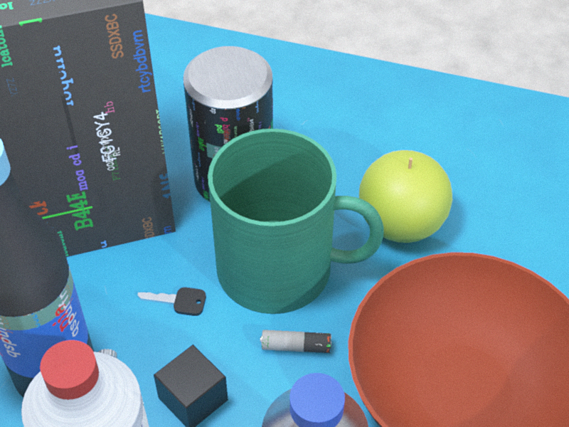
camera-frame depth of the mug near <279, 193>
74.7 cm
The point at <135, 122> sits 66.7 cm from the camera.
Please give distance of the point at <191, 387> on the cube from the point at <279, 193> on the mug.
17.6 cm
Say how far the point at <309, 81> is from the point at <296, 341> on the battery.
28.3 cm
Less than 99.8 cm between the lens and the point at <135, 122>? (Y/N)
Y
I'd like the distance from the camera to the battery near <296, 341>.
69.4 cm
